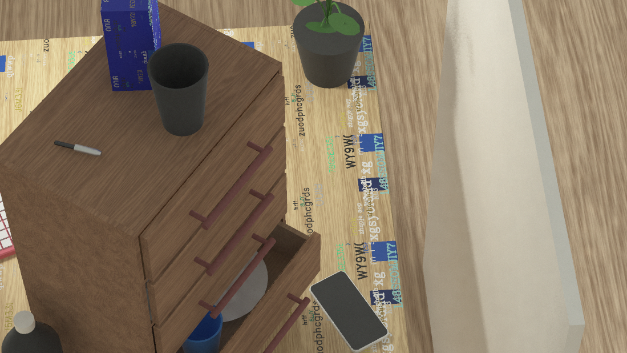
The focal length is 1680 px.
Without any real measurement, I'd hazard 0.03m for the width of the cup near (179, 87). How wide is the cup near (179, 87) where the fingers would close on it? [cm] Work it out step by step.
Distance: about 220.2 cm
Edges: (154, 97), (207, 81)
Size in the image = sqrt((207 - 154)^2 + (97 - 81)^2) = 55 px
True size = distance * size in the image / focal length = 220.2 * 55 / 1680 = 7.2 cm
